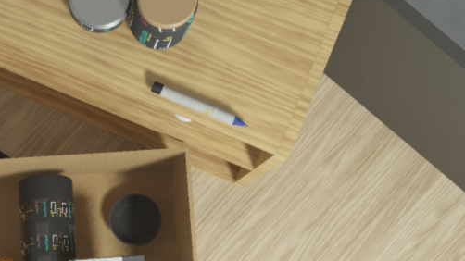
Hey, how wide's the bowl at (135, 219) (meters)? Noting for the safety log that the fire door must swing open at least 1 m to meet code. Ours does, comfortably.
0.09

